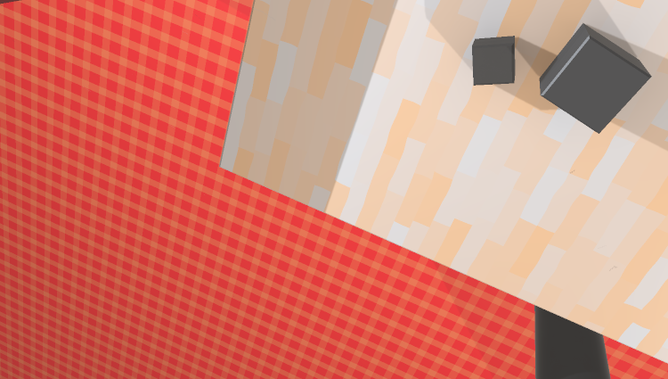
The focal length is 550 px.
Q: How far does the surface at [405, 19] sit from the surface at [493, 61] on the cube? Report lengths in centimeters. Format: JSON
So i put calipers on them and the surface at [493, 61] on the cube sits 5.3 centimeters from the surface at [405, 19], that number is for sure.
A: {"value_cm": 5.3}
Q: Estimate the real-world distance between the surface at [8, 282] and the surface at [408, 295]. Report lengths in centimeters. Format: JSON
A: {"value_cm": 127.7}
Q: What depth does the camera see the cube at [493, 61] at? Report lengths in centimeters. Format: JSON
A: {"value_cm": 26}
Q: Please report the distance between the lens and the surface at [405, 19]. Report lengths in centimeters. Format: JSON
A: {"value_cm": 28.3}
